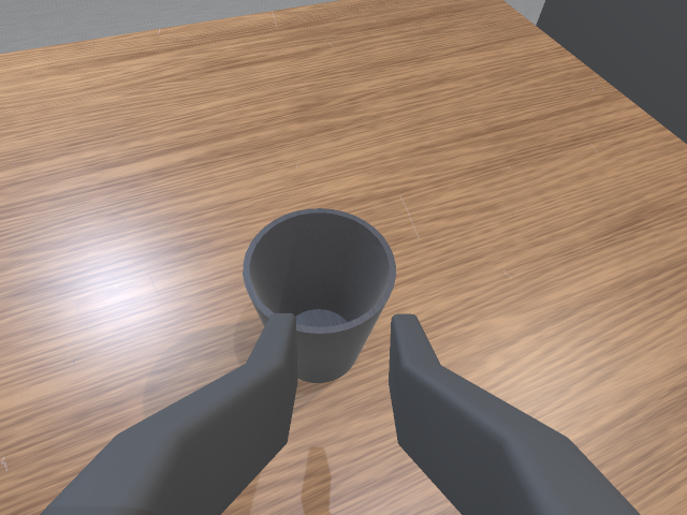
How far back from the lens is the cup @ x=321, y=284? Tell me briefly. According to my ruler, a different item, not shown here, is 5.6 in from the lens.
Depth: 10.6 in.
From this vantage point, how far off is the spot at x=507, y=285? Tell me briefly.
Approximately 12.1 in.
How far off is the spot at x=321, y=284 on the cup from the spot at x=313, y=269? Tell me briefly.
Close to 0.5 in.
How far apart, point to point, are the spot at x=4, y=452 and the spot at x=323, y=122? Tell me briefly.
Straight line: 12.1 in.
